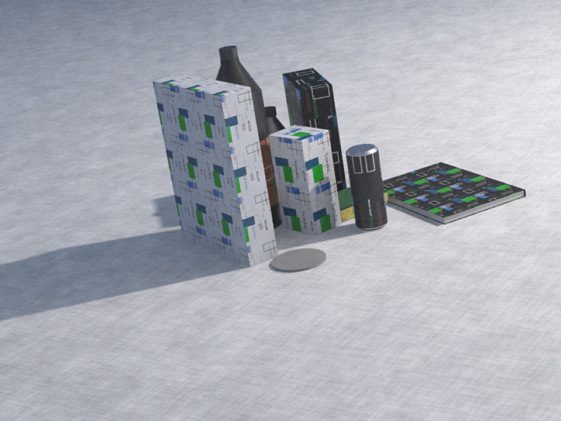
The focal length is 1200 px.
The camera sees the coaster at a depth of 187 centimeters.
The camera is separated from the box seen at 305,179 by 194 centimeters.
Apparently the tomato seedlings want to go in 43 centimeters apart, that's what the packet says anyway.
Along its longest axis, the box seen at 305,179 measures 18 centimeters.
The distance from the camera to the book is 203 centimeters.
